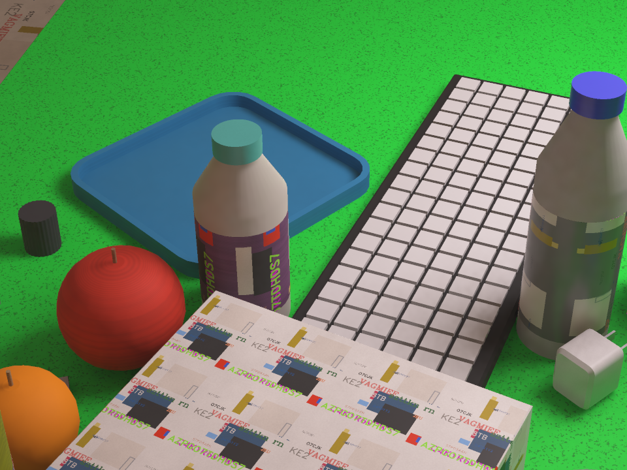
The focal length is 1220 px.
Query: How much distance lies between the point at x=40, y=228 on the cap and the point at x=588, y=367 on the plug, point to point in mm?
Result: ~379 mm
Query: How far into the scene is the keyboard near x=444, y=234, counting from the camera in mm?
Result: ~839 mm
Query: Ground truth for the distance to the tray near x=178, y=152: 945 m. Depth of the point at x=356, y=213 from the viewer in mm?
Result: ~886 mm
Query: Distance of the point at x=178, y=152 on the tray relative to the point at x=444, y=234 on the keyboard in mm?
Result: ~231 mm
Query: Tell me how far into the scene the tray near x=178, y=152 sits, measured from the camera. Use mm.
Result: Roughly 945 mm. The 945 m figure must have the wrong number or unit.
